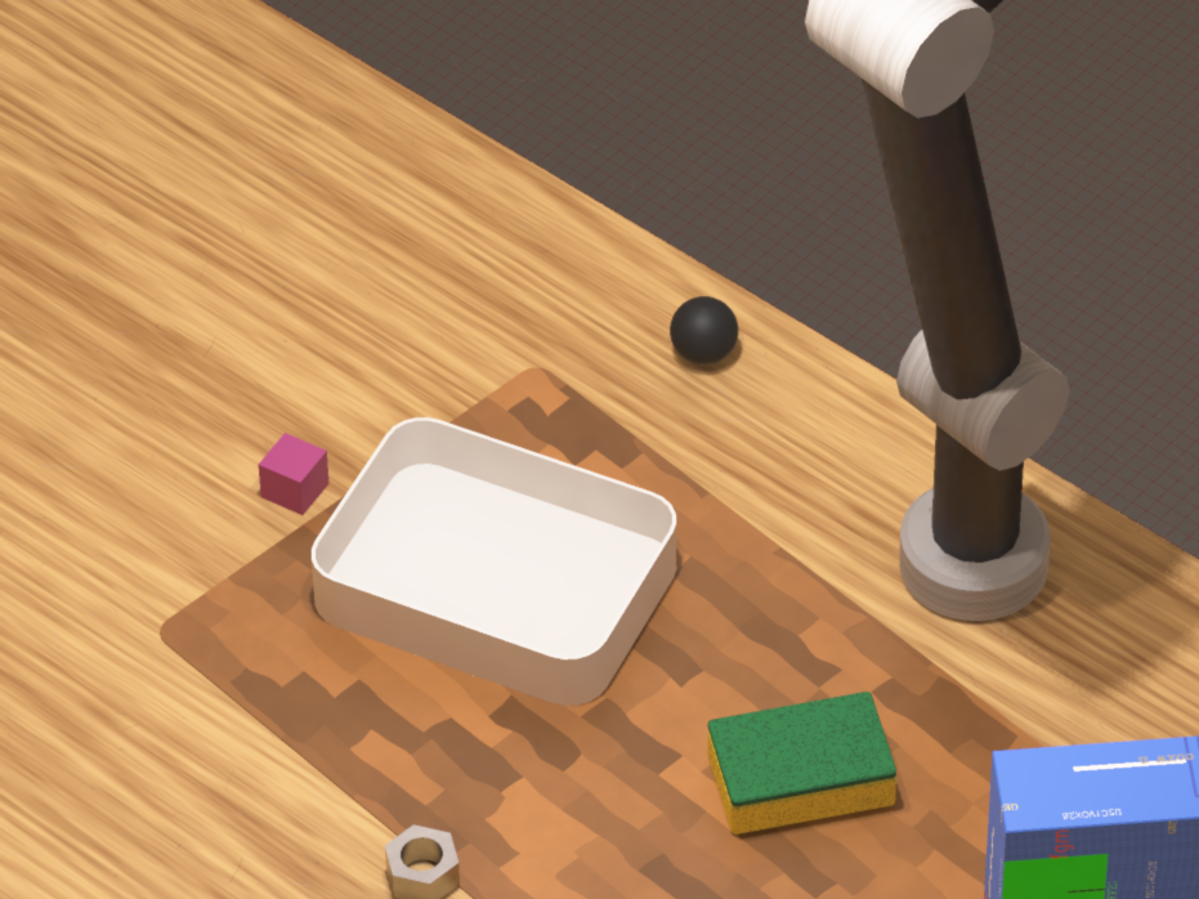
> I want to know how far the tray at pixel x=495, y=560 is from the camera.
3.53 m
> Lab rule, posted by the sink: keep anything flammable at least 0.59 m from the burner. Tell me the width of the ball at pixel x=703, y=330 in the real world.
0.04 m
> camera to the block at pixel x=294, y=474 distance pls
3.54 m
